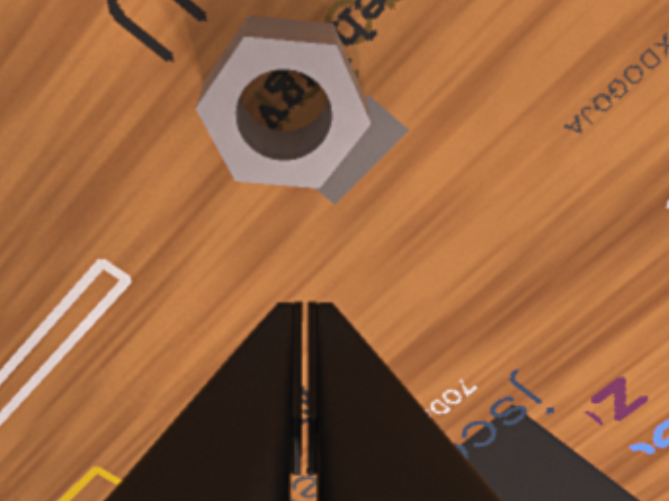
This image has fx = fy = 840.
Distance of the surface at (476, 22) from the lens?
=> Depth: 18.4 cm.
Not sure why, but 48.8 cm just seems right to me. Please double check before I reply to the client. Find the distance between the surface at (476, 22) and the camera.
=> 18.4 cm, roughly.
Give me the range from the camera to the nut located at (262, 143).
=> I'd estimate 18.5 cm.
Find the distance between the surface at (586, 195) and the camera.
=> 20.7 cm.
